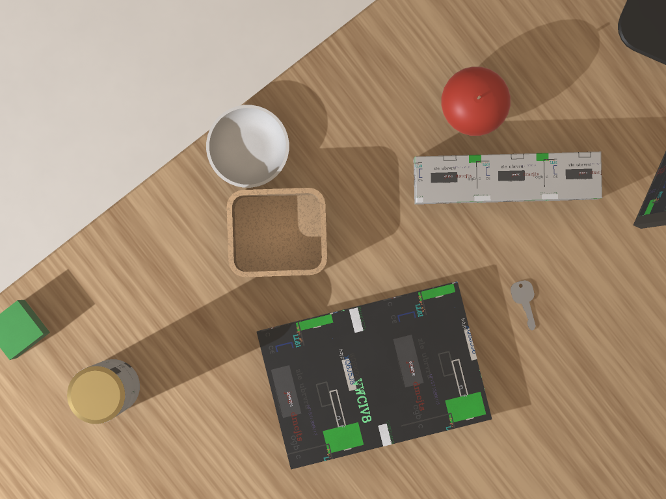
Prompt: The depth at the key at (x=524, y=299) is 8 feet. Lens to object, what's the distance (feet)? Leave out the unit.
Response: 8

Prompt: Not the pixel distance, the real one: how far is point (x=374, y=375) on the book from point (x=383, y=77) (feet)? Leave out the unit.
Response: 1.3

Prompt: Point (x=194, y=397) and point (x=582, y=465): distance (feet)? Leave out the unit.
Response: 1.8

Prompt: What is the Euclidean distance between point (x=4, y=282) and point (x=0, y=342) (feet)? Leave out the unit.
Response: 4

